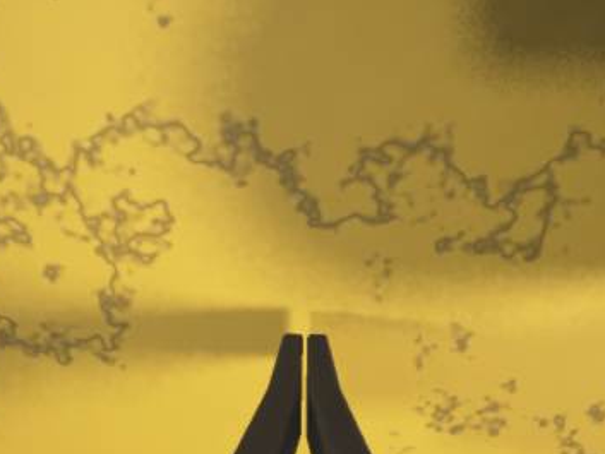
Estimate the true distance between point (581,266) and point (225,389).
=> Approx. 8.2 centimeters.
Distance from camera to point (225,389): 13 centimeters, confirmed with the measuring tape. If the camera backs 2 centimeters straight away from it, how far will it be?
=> 15 centimeters.
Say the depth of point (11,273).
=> Approx. 12 centimeters.
